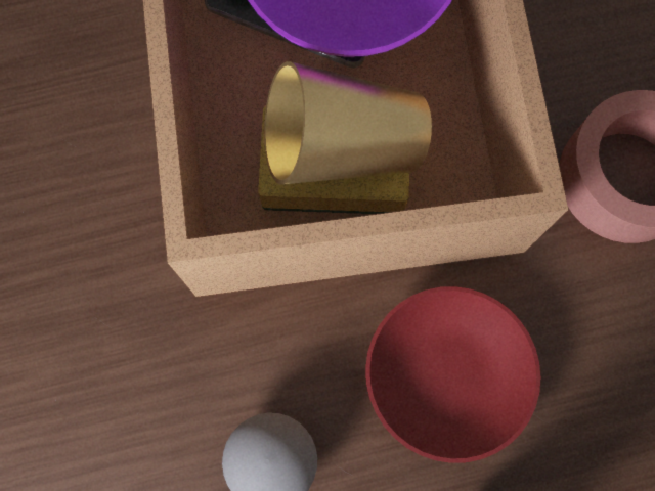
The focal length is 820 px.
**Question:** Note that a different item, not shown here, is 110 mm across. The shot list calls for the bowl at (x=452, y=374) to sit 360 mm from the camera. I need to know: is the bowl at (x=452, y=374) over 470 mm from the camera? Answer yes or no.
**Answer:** Yes

